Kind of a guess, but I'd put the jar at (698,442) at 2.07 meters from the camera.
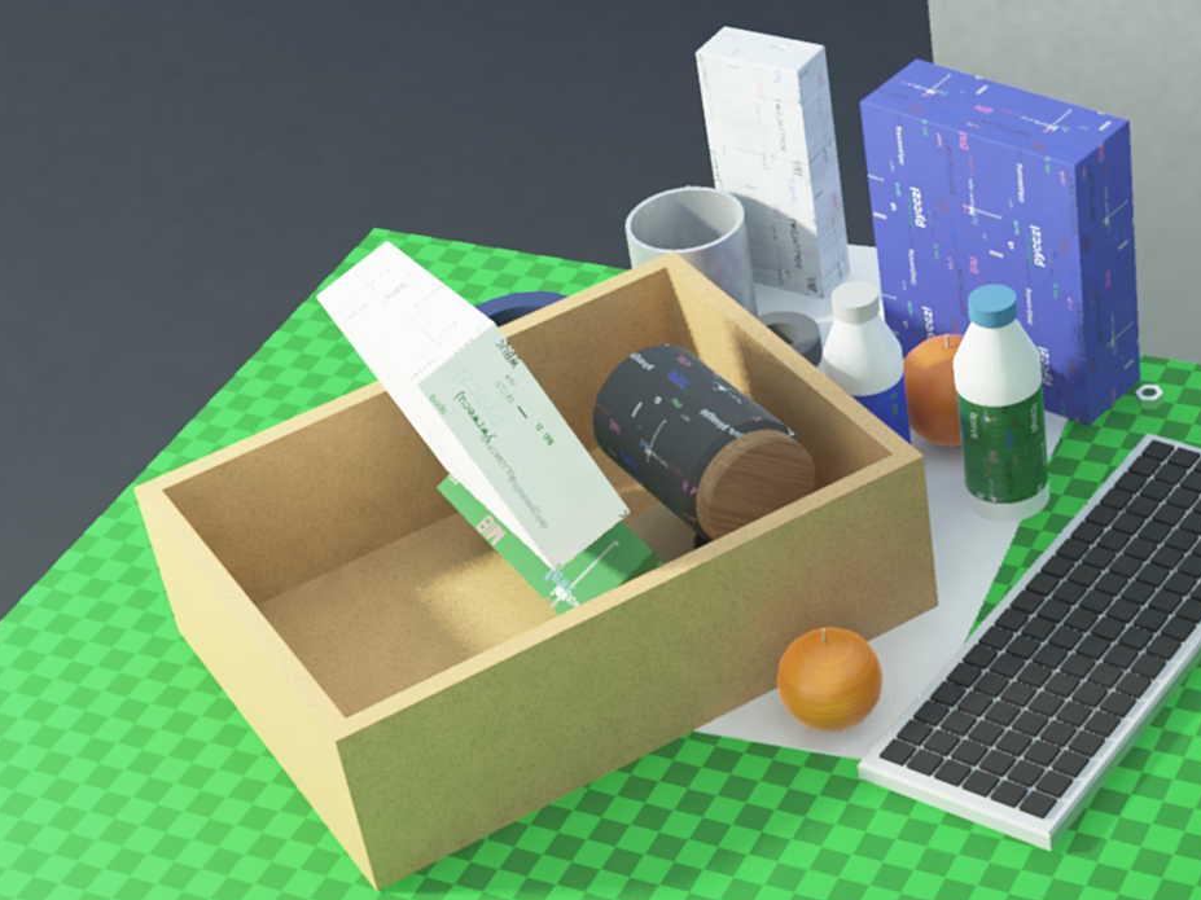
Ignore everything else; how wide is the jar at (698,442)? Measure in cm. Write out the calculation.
Distance ~ 179.8 cm
Edges: (655, 497), (744, 395)
Size in the image = sqrt((744 - 655)**2 + (497 - 395)**2) = 135 px
Focal length ~ 2890 px
Physical size = distance * size in the image / focal length = 179.8 * 135 / 2890 = 8.4 cm
